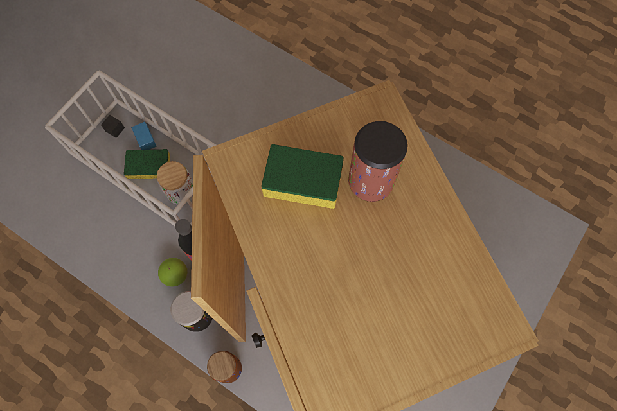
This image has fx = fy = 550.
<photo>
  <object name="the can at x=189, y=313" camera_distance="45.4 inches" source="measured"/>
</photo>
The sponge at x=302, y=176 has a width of 2.9 inches.
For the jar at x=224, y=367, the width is 2.8 inches.
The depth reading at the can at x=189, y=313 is 45.4 inches.
